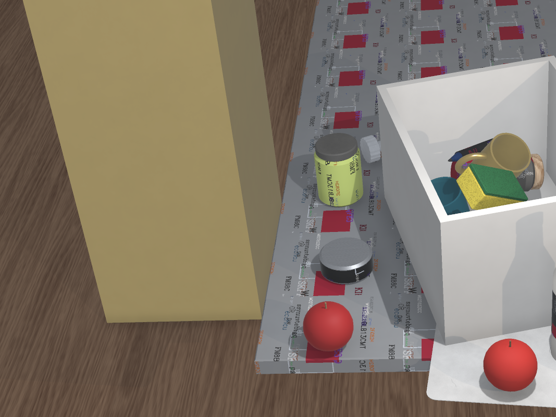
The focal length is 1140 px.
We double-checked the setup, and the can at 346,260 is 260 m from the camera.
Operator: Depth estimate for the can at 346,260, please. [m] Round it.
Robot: It looks closer to 1.8 m, so I'd double-check that 260 m.
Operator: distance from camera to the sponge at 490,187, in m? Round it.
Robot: 1.6 m.
